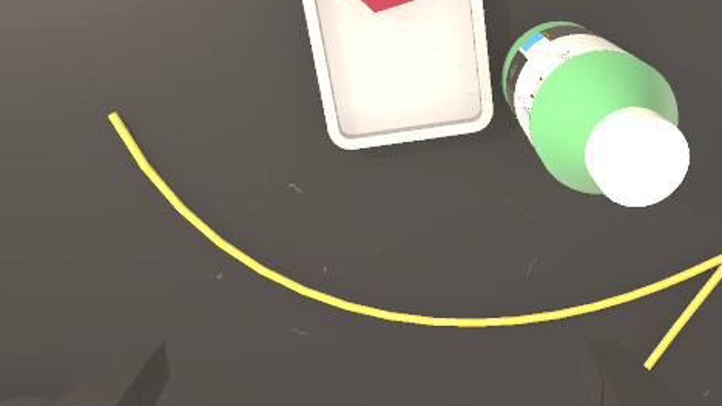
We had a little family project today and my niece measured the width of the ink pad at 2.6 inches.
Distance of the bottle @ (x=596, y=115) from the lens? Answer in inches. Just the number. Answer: 9.1
